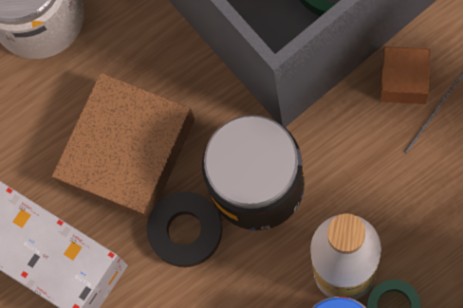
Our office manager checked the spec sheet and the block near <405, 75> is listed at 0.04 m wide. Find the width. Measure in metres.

0.04 m

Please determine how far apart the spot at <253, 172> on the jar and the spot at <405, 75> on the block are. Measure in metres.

0.17 m

